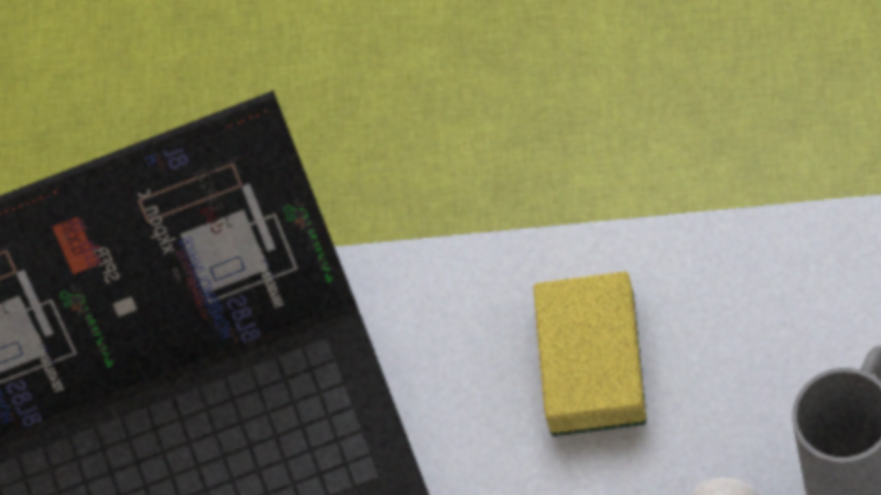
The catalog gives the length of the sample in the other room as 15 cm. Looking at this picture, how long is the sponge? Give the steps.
Distance from the camera ~ 283.9 cm
Endpoints: (581, 277), (596, 430)
Span in pixels = sqrt((596 - 581)**2 + (430 - 277)**2) = 154 px
Focal length ~ 4220 px
True span = distance from the camera * span in pixels / focal length = 283.9 * 154 / 4220 = 10.4 cm
